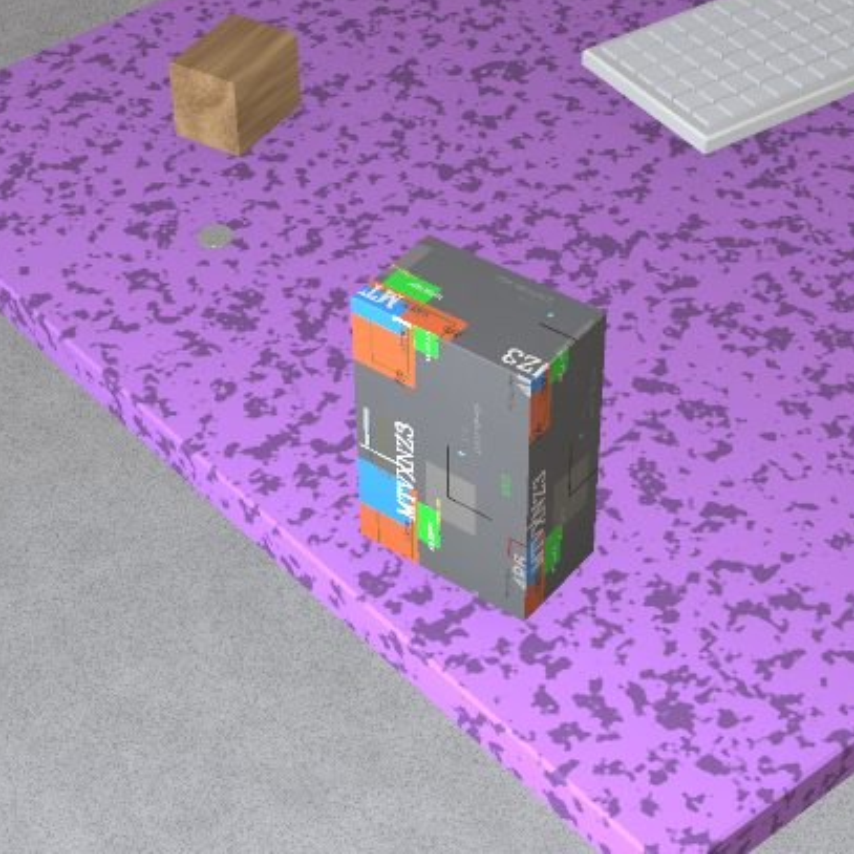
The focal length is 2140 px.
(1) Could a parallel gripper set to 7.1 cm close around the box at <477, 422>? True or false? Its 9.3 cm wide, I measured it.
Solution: False
